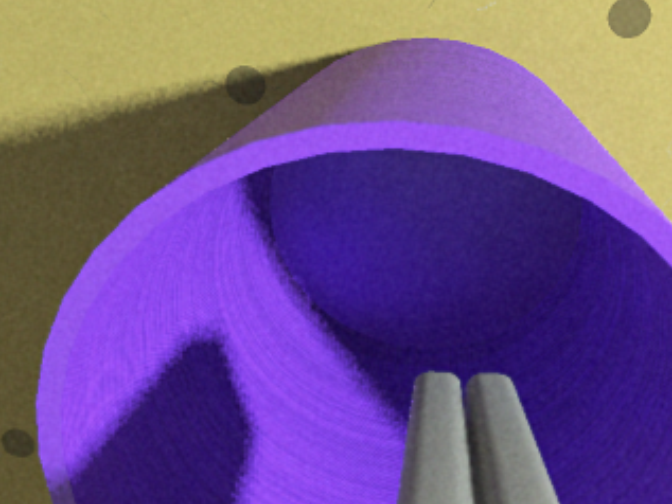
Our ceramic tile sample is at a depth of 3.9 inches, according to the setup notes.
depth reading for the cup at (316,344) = 8.5 inches
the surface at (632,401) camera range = 6.9 inches
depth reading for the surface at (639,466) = 6.6 inches
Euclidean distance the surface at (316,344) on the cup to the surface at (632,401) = 2.5 inches
